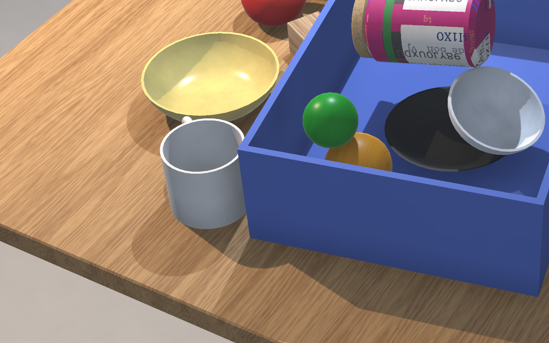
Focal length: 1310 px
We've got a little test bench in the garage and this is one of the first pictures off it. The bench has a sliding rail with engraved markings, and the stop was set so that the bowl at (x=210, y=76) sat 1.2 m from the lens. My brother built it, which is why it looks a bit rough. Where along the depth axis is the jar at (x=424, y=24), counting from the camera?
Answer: 1.05 m.
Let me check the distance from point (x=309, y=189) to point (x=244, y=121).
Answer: 0.19 m.
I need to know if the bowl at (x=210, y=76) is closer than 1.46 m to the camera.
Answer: Yep.
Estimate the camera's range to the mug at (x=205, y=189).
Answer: 1.02 m.
